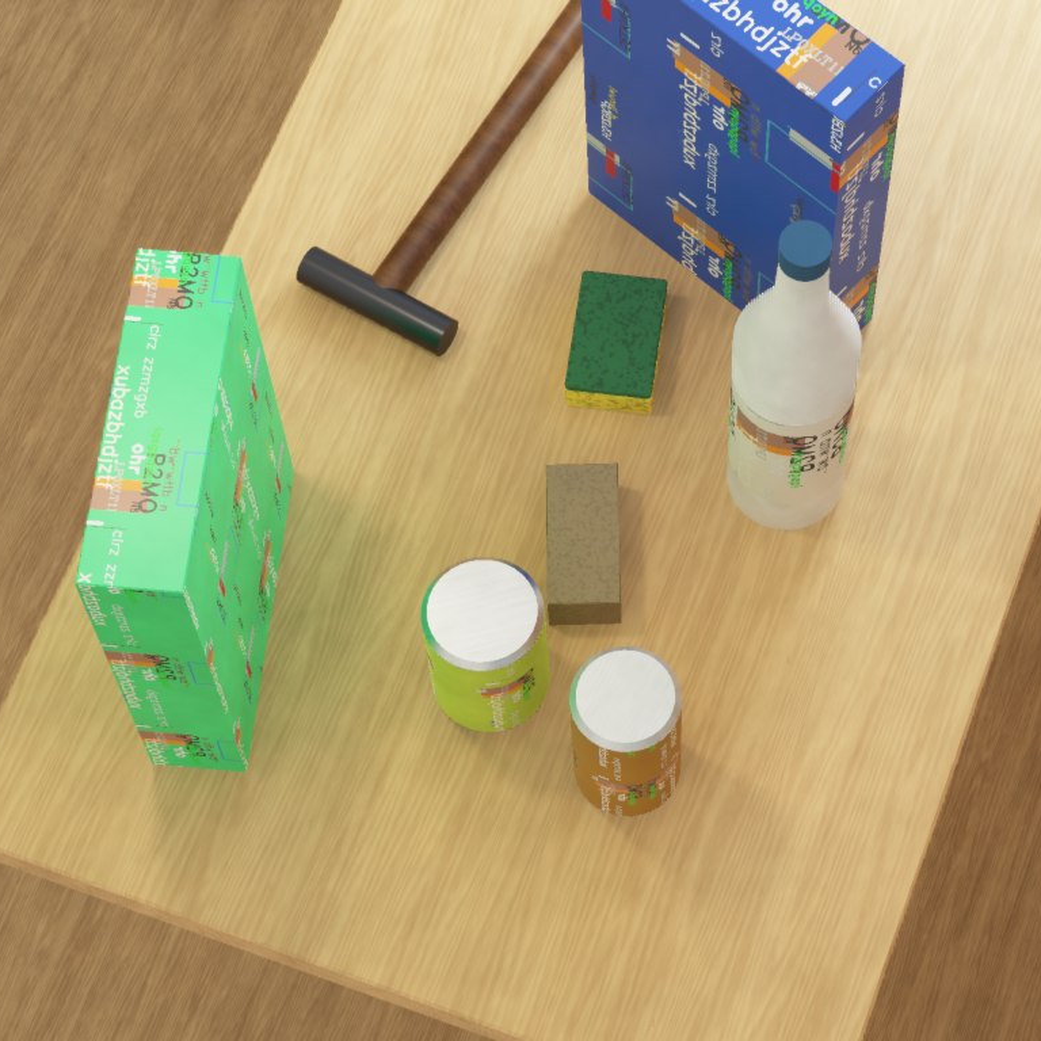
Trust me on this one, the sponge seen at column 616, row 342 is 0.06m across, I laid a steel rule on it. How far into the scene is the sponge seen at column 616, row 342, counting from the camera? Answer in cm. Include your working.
Real span ≈ 6.0 cm (your figure)
Opposite edges: (572, 336), (658, 348)
Span in the image = sqrt((658 - 572)^2 + (348 - 336)^2) = 87 px
Focal length ≈ 3080 px
Distance from the camera = focal length * real span / span in the image = 3080 * 6.0 / 87 = 212.4 cm
